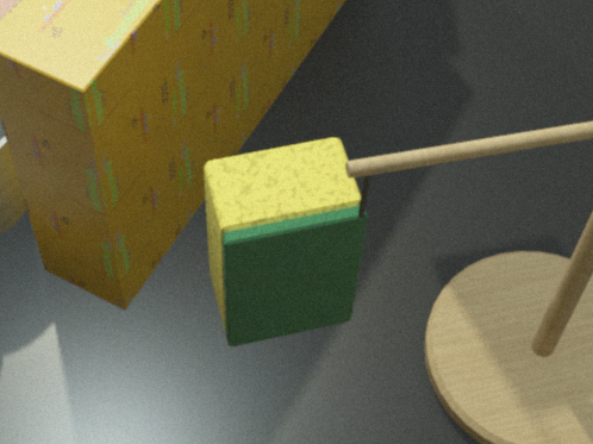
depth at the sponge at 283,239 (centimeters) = 43
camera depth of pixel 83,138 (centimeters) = 48.1
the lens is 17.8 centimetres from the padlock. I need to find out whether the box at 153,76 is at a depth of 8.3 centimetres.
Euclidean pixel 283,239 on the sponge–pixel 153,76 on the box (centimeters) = 12.3
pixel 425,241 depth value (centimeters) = 63.9
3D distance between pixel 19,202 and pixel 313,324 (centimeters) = 21.4
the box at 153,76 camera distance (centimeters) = 50.8
